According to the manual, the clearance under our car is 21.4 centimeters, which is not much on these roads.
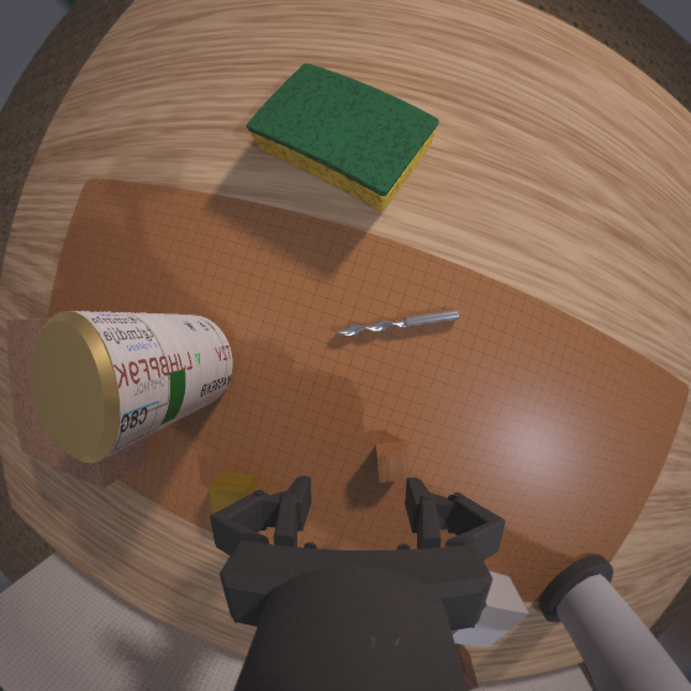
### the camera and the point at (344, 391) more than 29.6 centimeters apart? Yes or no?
no

